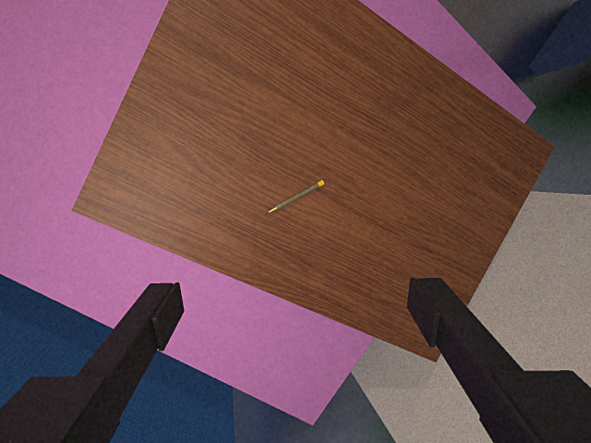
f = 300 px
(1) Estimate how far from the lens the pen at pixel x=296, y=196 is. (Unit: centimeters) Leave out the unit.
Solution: 41.6
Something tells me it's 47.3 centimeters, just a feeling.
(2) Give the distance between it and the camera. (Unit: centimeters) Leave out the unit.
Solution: 41.6
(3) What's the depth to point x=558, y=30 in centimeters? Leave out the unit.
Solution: 150
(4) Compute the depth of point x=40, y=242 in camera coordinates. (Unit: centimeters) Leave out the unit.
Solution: 36.1
